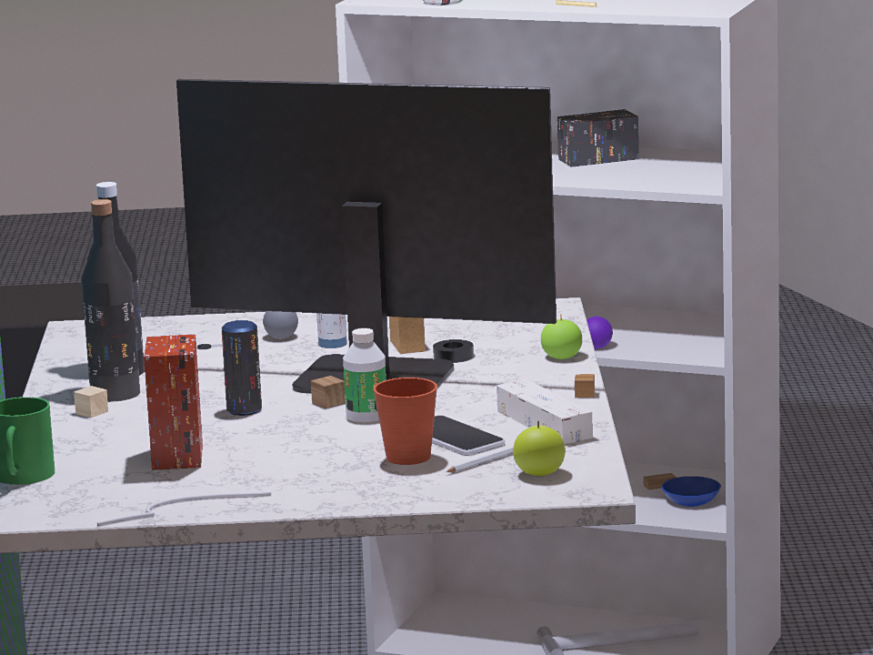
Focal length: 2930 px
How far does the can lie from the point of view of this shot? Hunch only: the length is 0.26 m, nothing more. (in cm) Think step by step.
True size ~ 14.2 cm
Edges: (238, 320), (244, 415)
Apparent size = sqrt((244 - 238)**2 + (415 - 320)**2) = 95 px
Distance from the camera = focal length * true size / apparent size = 2930 * 14.2 / 95 = 438.0 cm
